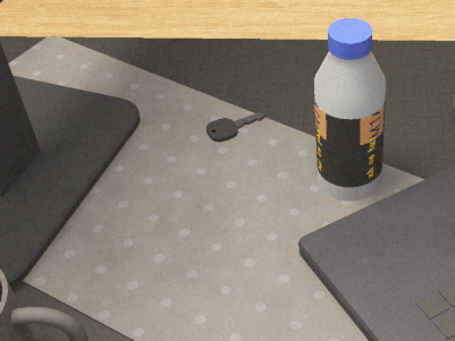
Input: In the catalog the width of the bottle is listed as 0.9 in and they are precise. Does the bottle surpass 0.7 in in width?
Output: yes
